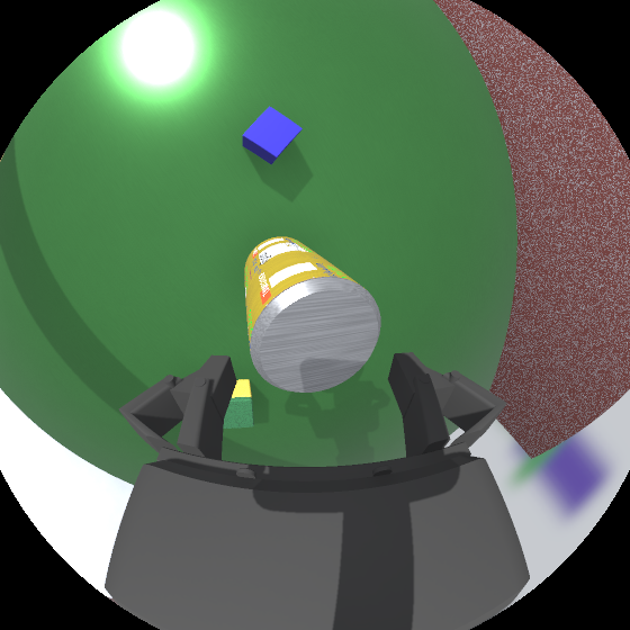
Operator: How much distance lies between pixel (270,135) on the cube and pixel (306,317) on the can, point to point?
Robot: 13.3 cm.
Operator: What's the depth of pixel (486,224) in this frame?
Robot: 25.6 cm.
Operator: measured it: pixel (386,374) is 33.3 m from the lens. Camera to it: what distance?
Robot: It looks closer to 33.3 cm, so I'd double-check that 33.3 m.
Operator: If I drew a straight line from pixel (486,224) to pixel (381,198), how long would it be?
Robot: 22 cm.
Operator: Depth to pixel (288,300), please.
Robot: 8.3 cm.
